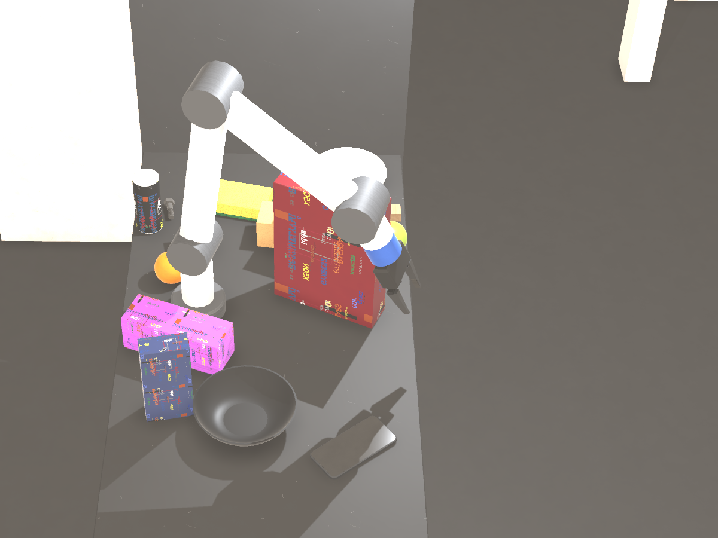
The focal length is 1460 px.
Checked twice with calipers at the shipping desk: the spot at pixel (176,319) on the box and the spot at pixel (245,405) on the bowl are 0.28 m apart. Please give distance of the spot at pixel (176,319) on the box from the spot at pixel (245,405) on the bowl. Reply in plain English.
Using the given value, 0.28 m.
